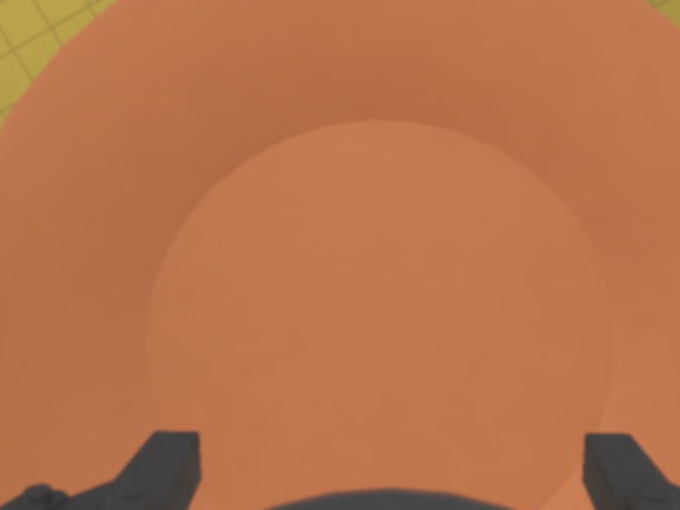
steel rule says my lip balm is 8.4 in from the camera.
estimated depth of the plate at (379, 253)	9 in
